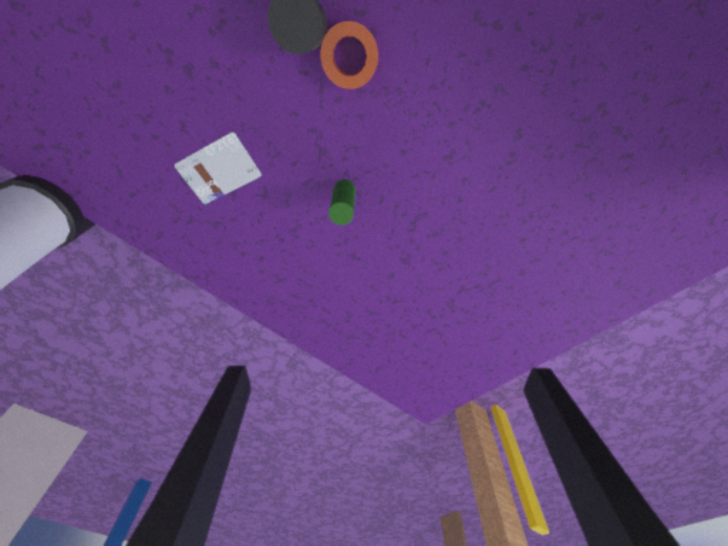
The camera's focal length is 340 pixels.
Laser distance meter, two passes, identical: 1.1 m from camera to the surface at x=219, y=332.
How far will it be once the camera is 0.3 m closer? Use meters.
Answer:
0.8
